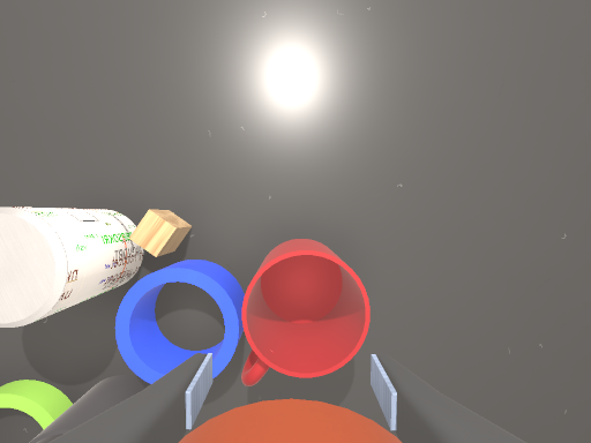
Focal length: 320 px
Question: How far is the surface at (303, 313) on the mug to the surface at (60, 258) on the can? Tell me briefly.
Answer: Just about 7.6 inches.

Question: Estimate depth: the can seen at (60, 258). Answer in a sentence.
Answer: It's about 7.7 inches away.

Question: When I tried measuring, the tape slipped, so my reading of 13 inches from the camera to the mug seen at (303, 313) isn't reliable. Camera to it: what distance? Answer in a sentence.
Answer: It's about 11.9 inches away.

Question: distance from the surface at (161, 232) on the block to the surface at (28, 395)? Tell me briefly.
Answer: Approximately 7.6 inches.

